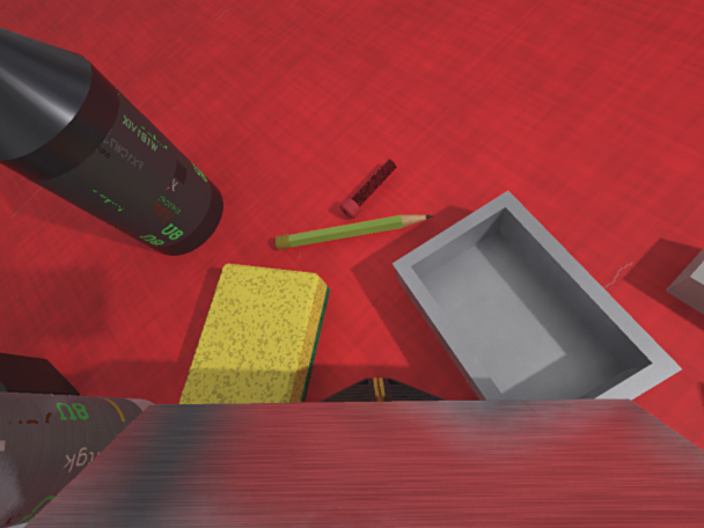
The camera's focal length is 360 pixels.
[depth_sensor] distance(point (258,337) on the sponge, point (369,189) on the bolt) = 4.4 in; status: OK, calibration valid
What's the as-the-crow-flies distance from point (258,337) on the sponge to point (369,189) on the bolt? 4.4 in
